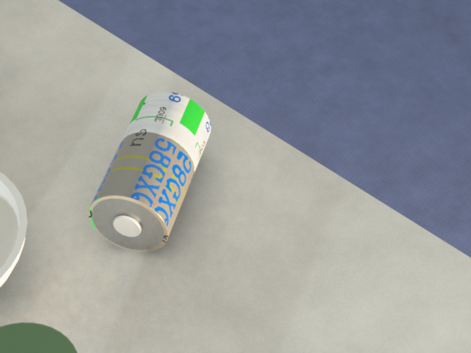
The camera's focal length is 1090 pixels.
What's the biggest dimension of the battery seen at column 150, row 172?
69 millimeters
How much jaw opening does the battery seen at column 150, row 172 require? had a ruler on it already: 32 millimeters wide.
32 millimeters
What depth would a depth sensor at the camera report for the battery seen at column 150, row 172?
421 millimeters
